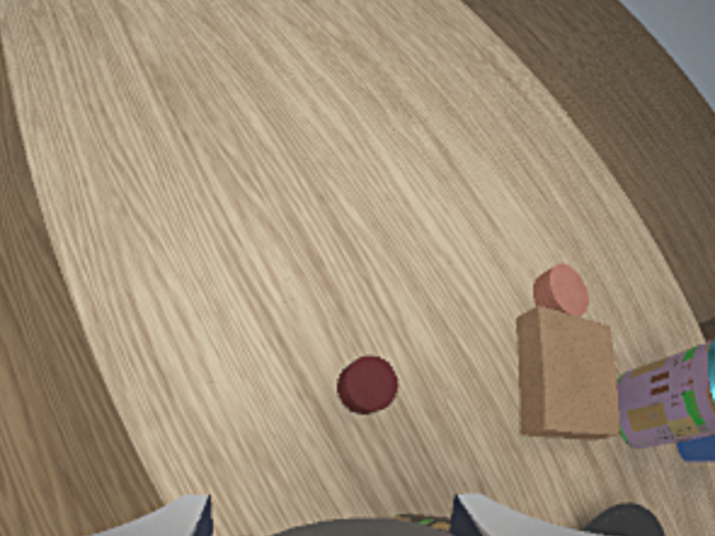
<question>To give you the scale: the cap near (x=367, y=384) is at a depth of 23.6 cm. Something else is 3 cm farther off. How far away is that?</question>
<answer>26.6 cm</answer>
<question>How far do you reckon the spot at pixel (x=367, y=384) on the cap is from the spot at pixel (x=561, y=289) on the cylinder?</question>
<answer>17.1 cm</answer>
